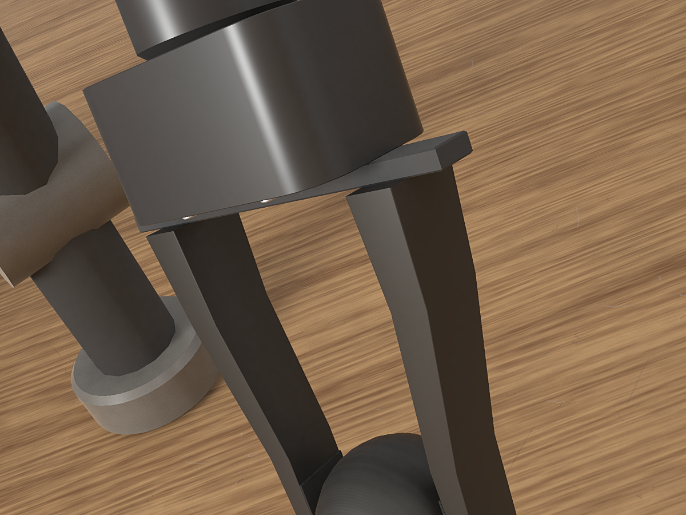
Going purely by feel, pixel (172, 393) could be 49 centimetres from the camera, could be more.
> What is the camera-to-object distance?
52.4 centimetres.
